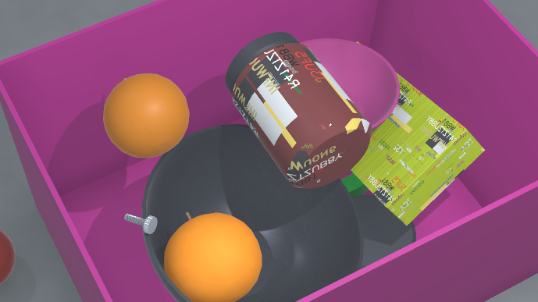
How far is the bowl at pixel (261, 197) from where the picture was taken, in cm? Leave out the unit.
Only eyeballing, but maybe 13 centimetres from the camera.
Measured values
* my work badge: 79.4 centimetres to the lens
82.1

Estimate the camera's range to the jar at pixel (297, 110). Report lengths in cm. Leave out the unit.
68.4

